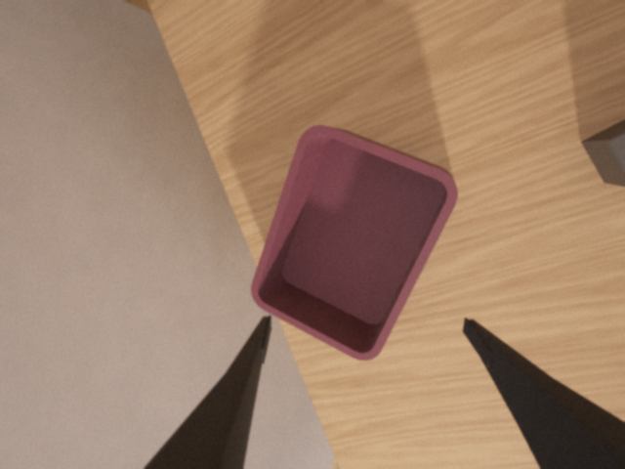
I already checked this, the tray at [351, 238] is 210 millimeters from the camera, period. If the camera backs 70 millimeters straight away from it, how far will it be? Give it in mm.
That comes to 280 millimeters.
